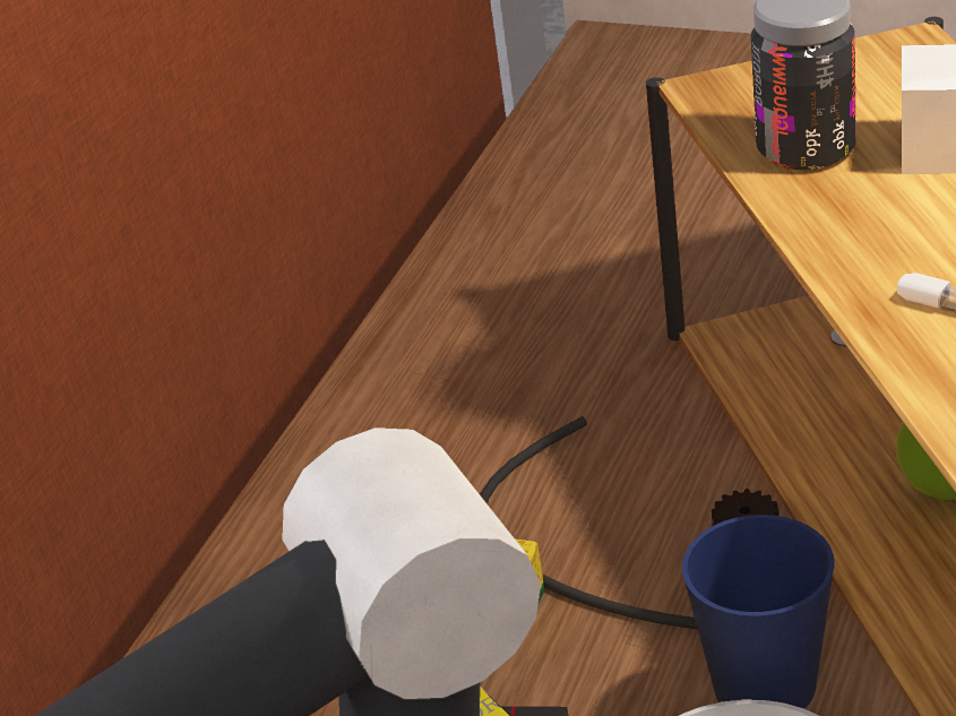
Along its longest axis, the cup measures 106 millimetres.
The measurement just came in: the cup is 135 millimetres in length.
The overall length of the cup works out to 135 millimetres.
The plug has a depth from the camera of 1430 millimetres.
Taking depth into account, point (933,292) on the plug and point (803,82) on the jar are 221 millimetres apart.
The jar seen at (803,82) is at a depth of 1543 millimetres.
